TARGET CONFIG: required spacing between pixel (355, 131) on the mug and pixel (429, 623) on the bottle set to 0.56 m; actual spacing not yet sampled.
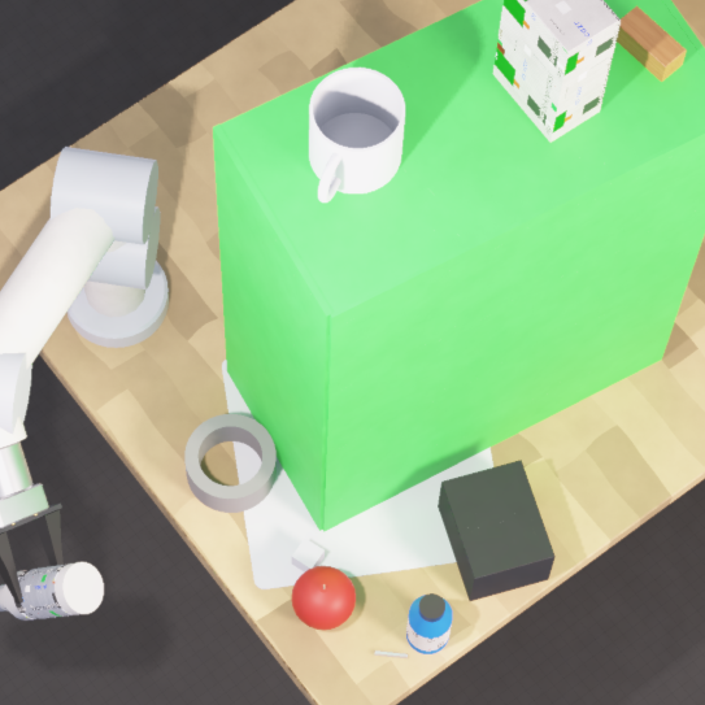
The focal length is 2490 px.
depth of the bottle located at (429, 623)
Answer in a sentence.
Seen from the camera, the bottle located at (429, 623) lies at a depth of 2.81 m.

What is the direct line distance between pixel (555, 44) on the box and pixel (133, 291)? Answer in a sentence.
Going straight from pixel (555, 44) on the box to pixel (133, 291) covers 0.81 m.

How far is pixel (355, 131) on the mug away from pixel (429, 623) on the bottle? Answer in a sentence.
Going straight from pixel (355, 131) on the mug to pixel (429, 623) on the bottle covers 0.63 m.

